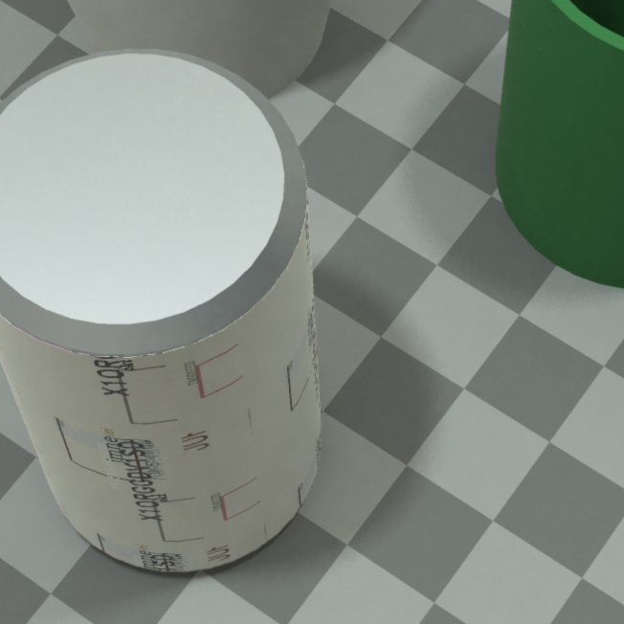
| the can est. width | 6.6 cm. |
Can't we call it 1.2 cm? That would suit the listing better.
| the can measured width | 6.6 cm. |
